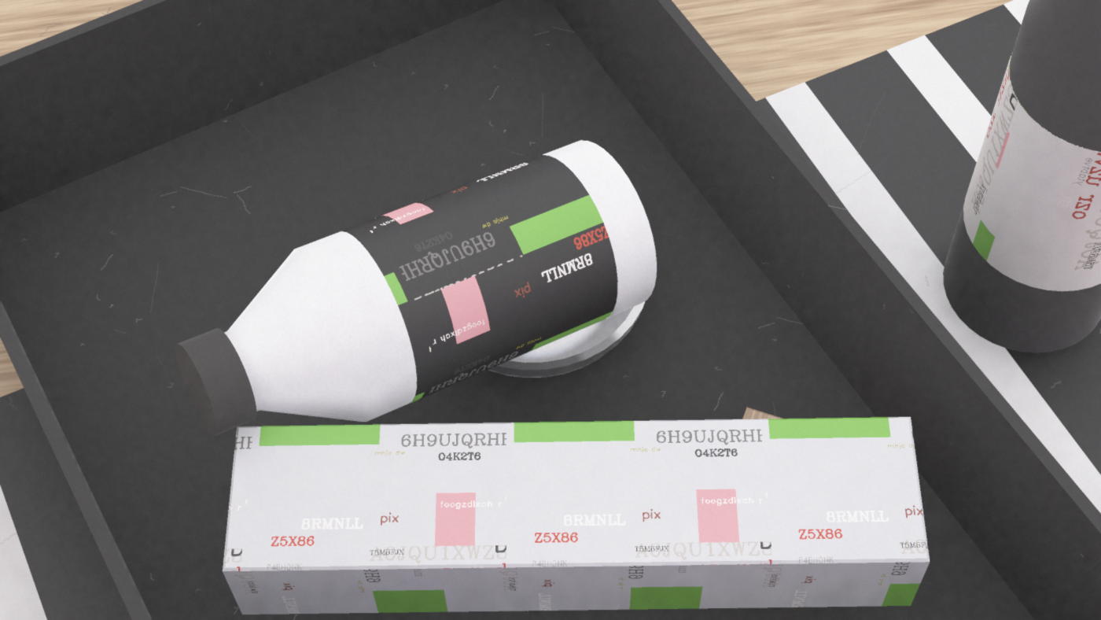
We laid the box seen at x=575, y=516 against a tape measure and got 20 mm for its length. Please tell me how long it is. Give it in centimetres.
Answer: Roughly 20 centimeters. The 20 mm figure must have the wrong number or unit.
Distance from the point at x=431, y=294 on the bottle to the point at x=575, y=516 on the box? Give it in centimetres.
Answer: Approximately 8 centimeters.
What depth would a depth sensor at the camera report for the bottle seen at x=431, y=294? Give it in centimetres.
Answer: Approximately 52 centimeters.
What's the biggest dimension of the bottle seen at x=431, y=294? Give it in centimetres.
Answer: Approximately 15 centimeters.
